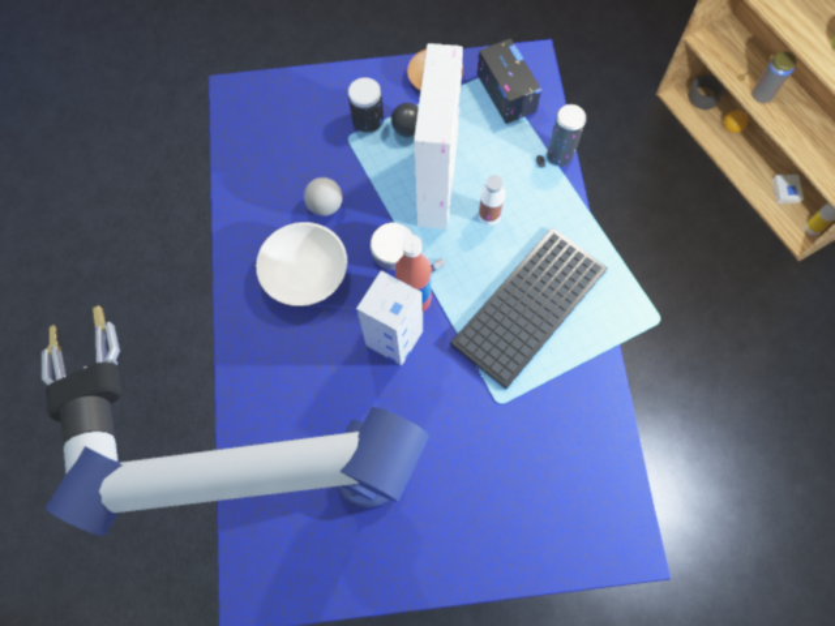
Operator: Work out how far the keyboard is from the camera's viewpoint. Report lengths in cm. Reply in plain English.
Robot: 134.2 centimeters or so.
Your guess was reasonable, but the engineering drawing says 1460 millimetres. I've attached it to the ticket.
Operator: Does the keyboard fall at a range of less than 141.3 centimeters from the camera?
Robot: no
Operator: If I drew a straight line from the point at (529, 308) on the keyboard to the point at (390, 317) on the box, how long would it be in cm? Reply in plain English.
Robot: It comes to 33.1 centimeters.
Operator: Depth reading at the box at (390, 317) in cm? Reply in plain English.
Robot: It's 126.1 centimeters away.
